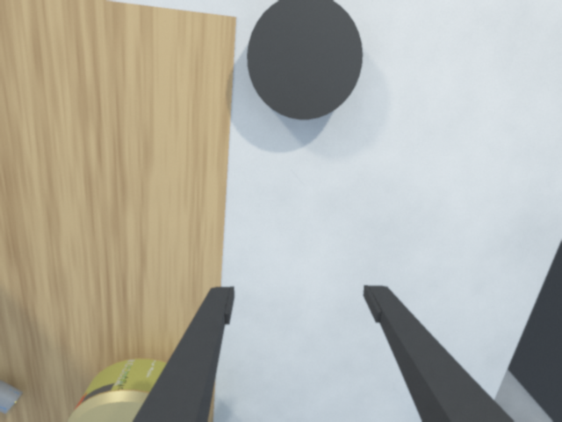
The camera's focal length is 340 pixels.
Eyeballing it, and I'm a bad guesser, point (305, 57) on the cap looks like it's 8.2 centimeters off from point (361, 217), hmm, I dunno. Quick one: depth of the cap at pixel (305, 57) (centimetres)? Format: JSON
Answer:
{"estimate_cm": 16.3}
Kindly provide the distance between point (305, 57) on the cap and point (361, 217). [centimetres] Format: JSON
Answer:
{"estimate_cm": 9.7}
